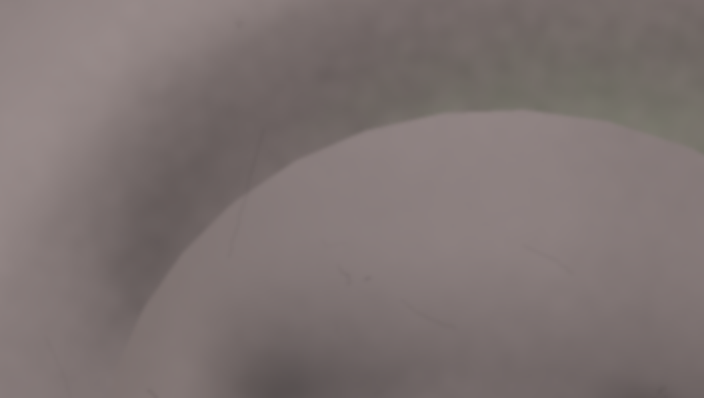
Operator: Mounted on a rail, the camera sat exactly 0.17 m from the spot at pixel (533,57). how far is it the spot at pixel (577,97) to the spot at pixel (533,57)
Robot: about 0.008 m
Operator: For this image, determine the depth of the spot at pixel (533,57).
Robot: 0.17 m
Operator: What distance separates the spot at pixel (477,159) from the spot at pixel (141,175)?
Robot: about 0.052 m
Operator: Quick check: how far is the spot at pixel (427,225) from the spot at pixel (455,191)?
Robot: about 0.007 m
